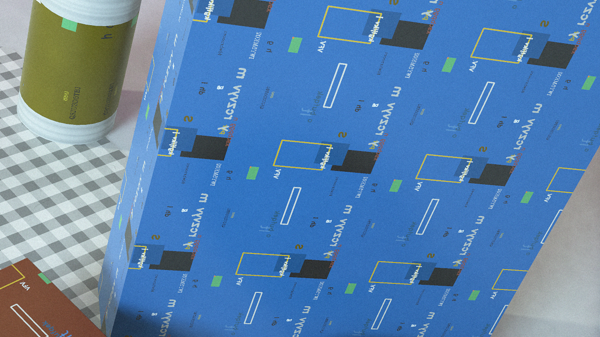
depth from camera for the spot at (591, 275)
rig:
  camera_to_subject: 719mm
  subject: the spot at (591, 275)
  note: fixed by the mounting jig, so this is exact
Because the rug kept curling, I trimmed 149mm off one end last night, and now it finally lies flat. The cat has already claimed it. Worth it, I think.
719mm
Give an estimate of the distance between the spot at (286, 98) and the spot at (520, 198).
about 138mm
